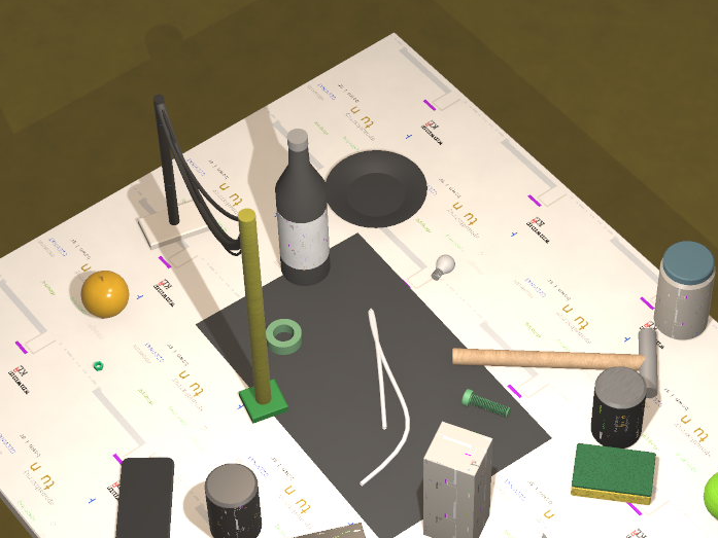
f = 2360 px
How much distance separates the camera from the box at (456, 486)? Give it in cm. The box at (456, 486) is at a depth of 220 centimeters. 220 centimeters
